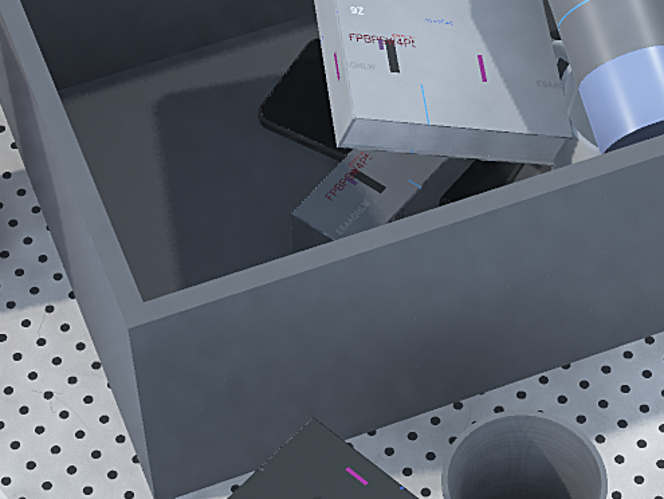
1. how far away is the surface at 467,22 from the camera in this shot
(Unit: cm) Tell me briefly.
Somewhere near 127.1 centimetres.
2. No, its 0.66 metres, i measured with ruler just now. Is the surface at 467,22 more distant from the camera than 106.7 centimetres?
No.
